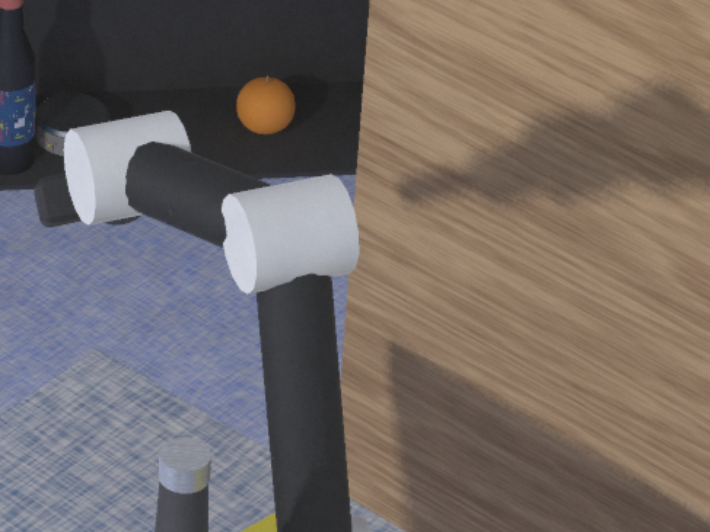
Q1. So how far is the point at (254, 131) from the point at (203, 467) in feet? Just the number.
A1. 7.5

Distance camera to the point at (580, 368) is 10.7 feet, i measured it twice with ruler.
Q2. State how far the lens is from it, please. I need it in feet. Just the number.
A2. 10.7

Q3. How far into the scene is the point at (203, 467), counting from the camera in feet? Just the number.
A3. 8.2

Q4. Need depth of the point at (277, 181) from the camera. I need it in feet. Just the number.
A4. 16.1

